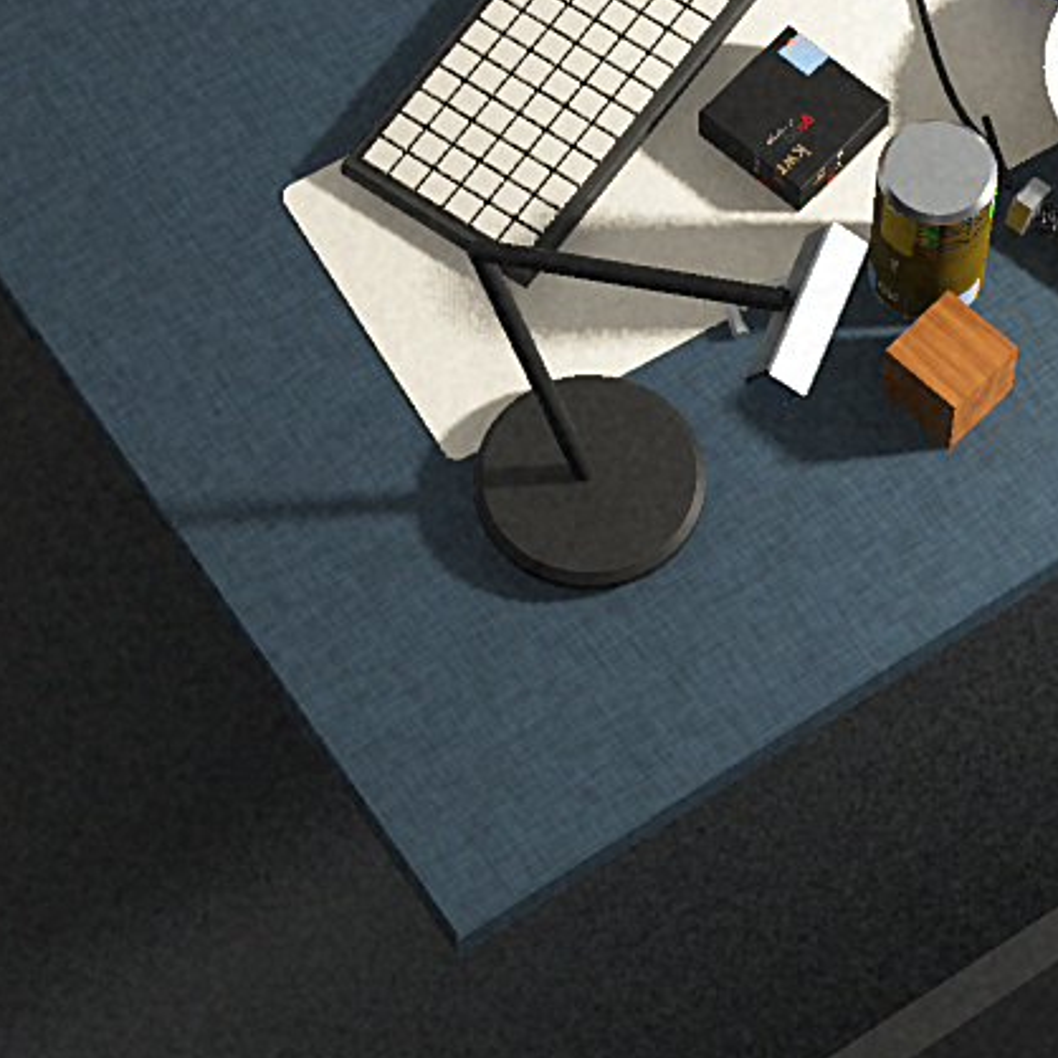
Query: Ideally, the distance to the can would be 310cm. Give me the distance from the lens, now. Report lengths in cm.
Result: 264
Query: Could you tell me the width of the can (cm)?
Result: 6
